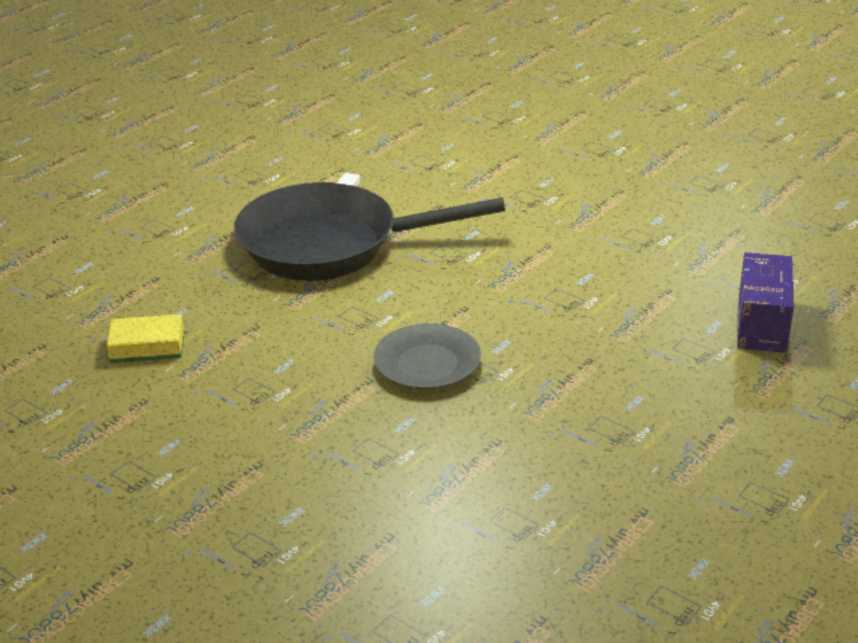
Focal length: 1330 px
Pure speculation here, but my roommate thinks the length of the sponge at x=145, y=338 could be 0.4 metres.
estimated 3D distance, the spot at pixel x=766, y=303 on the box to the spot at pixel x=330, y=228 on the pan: 0.7 metres
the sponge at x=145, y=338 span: 0.1 metres
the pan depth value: 2.1 metres
